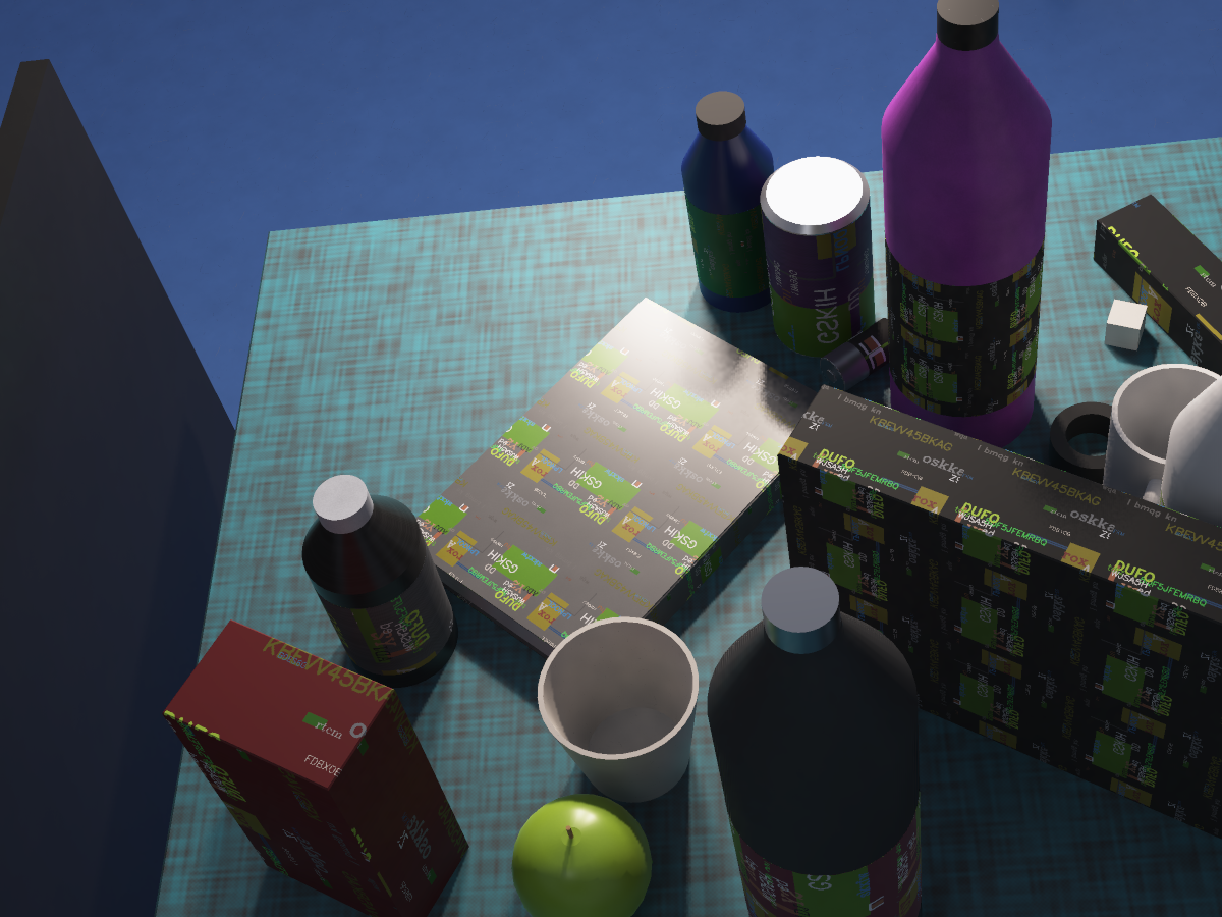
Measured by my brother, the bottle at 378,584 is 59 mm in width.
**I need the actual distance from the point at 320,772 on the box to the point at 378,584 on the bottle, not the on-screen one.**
153 mm

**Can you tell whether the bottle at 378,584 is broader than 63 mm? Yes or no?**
No

